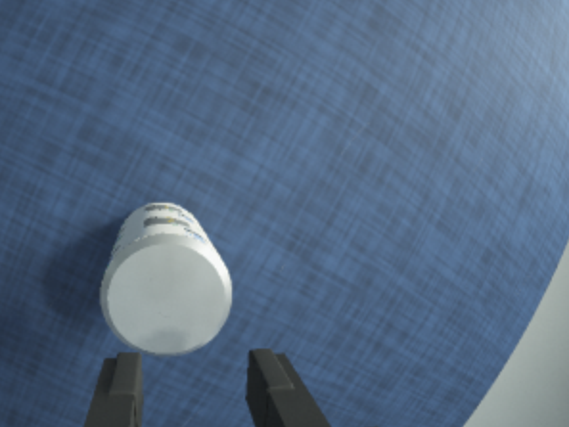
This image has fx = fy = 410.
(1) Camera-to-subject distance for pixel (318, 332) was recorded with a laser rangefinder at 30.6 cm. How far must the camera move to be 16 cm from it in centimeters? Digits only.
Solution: 14.6
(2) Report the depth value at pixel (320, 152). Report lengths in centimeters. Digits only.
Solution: 28.3
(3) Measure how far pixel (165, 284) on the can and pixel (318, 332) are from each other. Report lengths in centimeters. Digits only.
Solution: 17.6
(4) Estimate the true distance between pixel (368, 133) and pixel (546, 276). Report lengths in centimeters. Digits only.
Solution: 27.3
